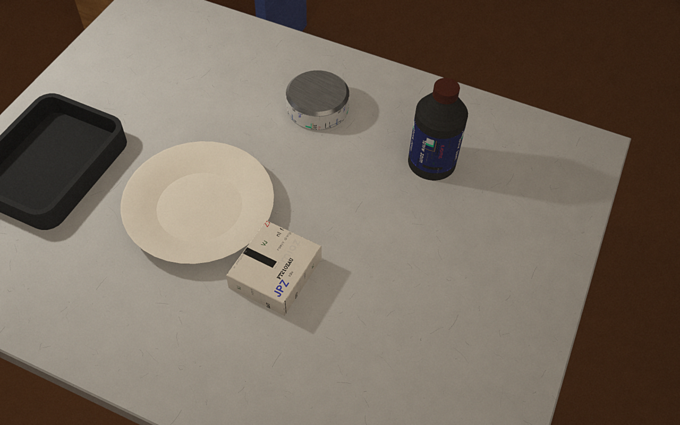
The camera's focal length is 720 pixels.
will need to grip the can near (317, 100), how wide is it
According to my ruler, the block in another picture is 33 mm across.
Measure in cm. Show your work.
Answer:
Depth ≈ 95.3 cm
Opposite edges: (286, 100), (348, 100)
Span in pixels = 348 - 286 = 62 px
Real span = depth * span in pixels / focal length = 95.3 * 62 / 720 = 8.2 cm
